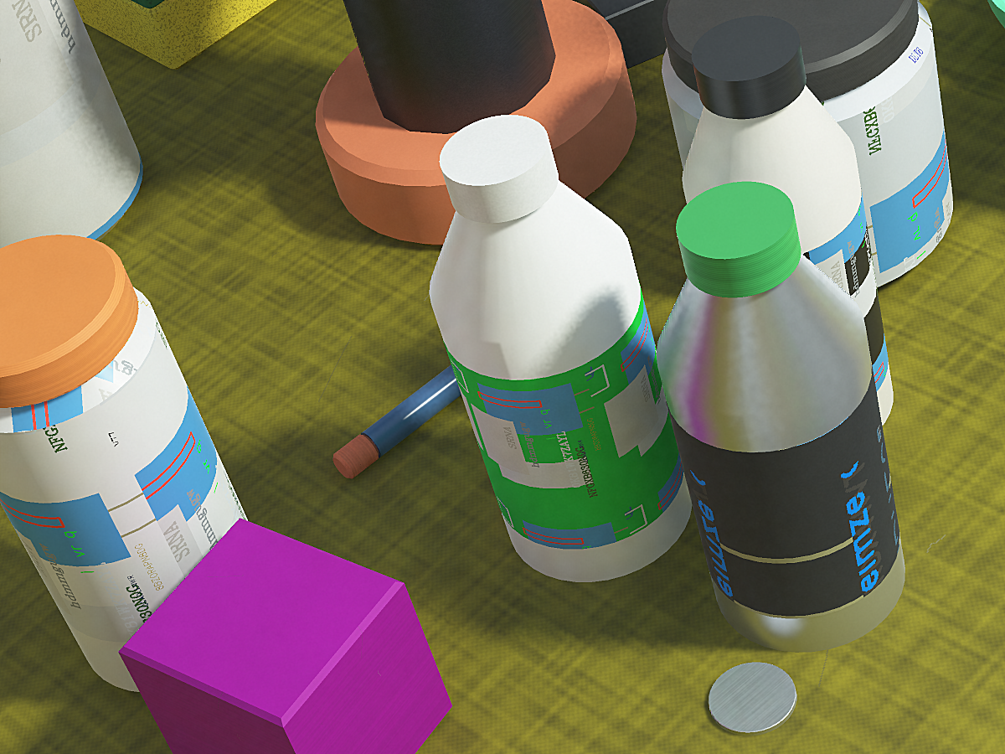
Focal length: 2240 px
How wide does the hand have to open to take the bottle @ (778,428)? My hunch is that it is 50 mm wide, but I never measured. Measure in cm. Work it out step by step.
Distance from the camera ~ 59.7 cm
Edges: (674, 434), (877, 399)
Size in the image = sqrt((877 - 674)**2 + (434 - 399)**2) = 206 px
Actual size = distance from the camera * size in the image / focal length = 59.7 * 206 / 2240 = 5.5 cm
